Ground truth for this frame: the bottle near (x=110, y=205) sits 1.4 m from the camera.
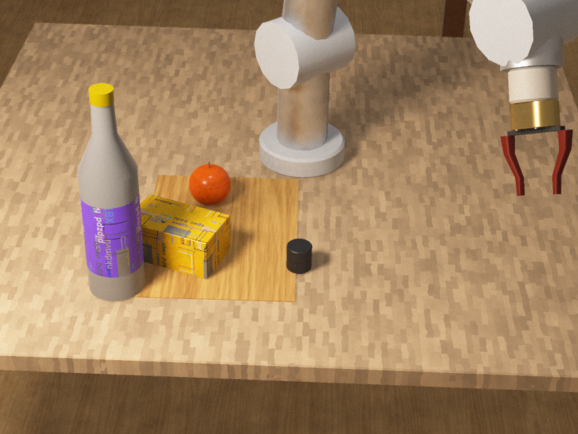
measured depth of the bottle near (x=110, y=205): 1.4 m
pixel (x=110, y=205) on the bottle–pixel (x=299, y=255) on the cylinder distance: 0.28 m
